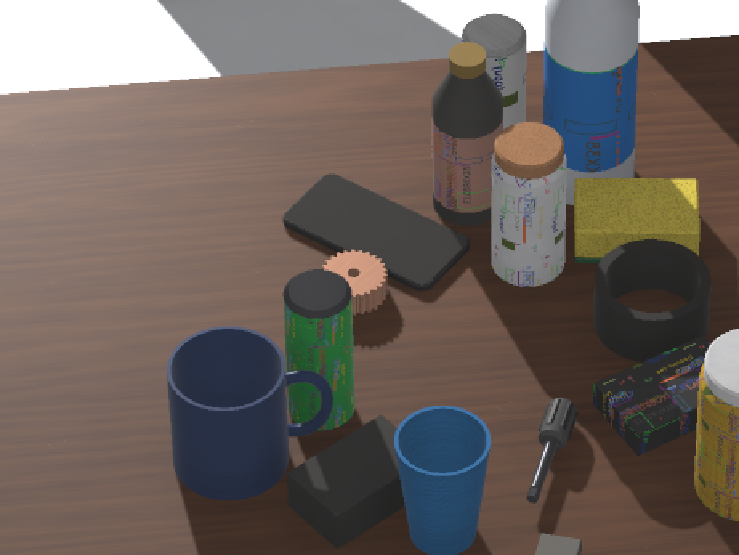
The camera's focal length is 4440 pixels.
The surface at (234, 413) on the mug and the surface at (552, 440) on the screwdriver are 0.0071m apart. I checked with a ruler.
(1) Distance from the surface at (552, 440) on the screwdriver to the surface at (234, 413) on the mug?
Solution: It looks closer to 0.26m, so I'd double-check that 0.0071m.
